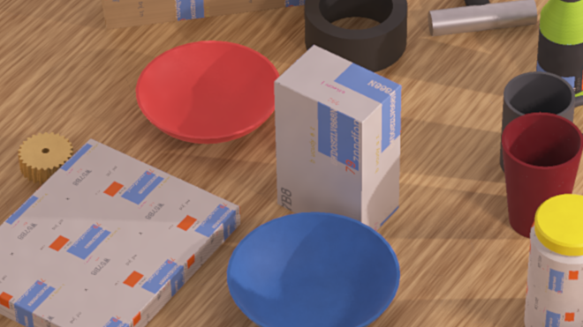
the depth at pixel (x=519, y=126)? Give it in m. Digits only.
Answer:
2.26
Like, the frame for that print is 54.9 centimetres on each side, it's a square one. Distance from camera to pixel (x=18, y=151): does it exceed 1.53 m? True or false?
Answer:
True
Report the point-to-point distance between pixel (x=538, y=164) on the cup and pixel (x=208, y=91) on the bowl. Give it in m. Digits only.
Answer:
0.36
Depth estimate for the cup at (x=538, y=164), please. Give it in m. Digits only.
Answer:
2.29
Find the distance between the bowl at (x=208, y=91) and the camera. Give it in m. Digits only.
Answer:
2.43
